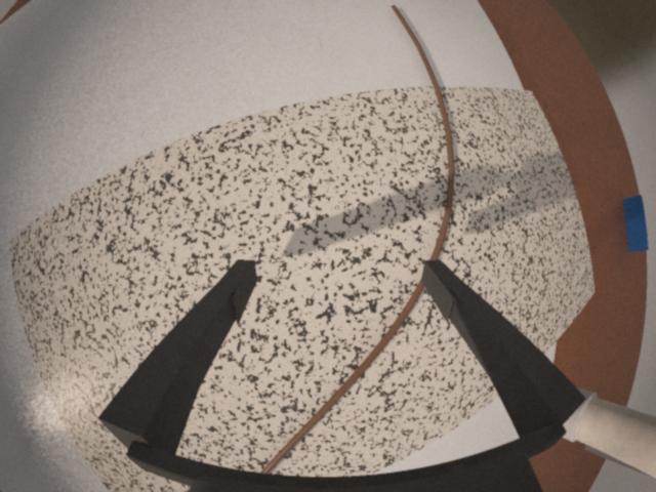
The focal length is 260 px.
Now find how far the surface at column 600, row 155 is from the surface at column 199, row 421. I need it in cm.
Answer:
Around 299.8 centimetres, point to point.
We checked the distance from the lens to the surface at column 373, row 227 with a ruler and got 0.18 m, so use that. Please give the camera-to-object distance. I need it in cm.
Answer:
Based on your figure, 18 centimetres.
